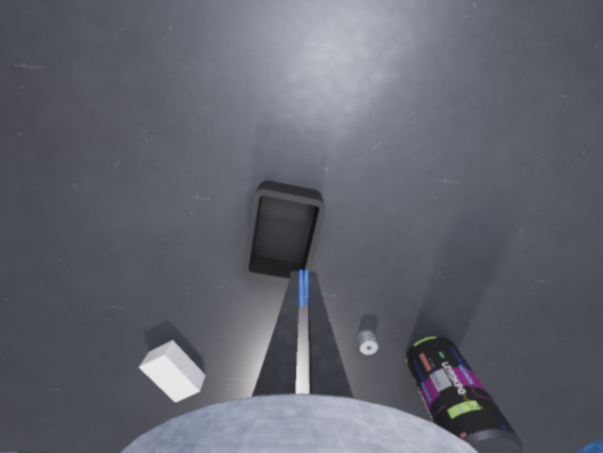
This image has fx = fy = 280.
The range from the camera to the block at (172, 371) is 34.5 centimeters.
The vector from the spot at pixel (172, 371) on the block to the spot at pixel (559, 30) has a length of 52.3 centimeters.
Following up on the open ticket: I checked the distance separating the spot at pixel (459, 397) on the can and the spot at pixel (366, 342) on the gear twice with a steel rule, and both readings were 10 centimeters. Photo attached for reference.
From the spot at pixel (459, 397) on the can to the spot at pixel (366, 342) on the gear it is 10 centimeters.
